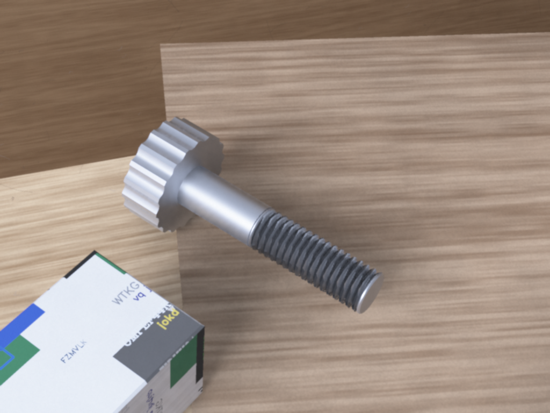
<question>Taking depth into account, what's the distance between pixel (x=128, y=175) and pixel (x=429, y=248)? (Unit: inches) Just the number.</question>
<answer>4.4</answer>
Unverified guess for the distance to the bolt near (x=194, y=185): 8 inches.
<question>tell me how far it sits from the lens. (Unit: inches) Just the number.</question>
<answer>15</answer>
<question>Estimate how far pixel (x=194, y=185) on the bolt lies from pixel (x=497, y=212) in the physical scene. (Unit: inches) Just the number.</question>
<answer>4.6</answer>
